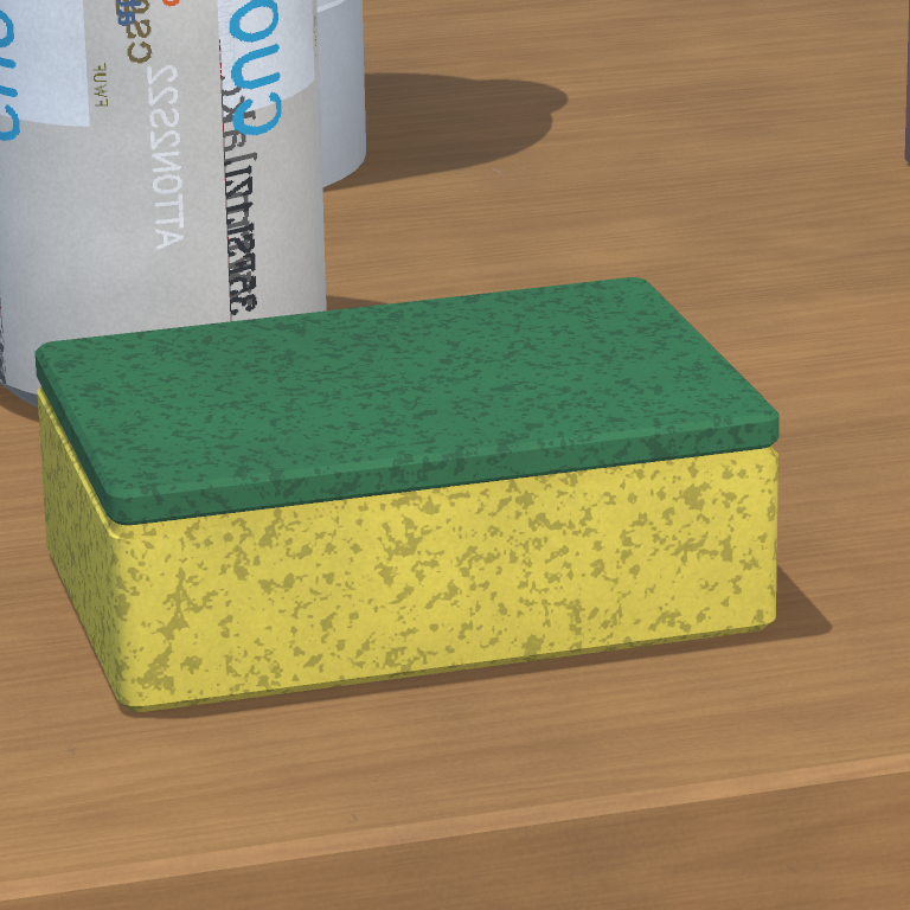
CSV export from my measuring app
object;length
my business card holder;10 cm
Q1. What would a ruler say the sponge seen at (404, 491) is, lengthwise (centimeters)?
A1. 12.6 cm

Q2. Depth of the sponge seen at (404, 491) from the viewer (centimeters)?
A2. 60.9 cm

